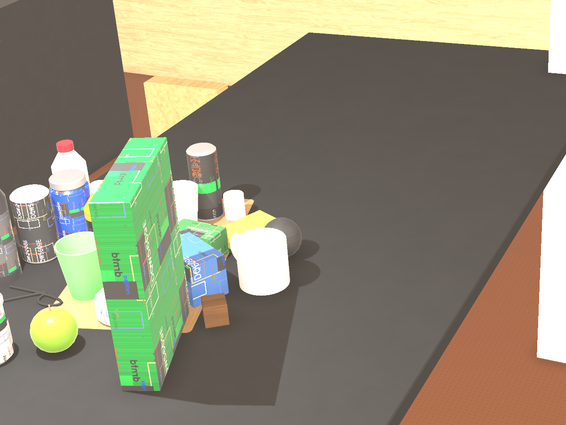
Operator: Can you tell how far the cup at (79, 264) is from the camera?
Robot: 1.61 metres
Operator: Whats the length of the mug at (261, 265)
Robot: 0.11 metres
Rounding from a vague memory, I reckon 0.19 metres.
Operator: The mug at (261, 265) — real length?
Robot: 0.11 metres
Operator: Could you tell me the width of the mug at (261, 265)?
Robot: 0.08 metres
